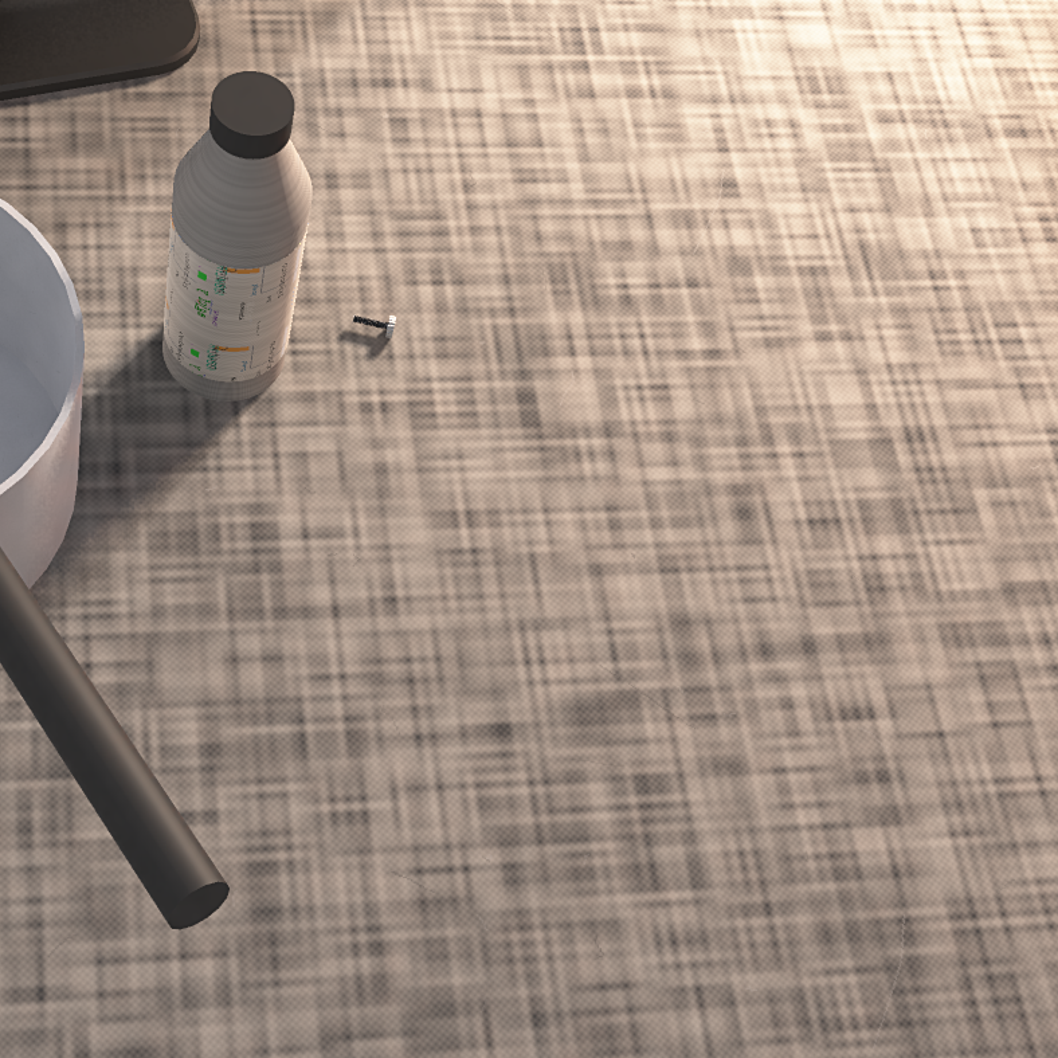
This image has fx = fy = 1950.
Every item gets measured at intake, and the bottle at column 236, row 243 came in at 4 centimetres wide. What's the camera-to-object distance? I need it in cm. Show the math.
True size ≈ 4.0 cm (from the question)
Endpoints: (171, 231), (303, 241)
Apparent size = sqrt((303 - 171)^2 + (241 - 231)^2) = 132 px
Distance from the camera = focal length * true size / apparent size = 1950 * 4.0 / 132 = 59.1 cm
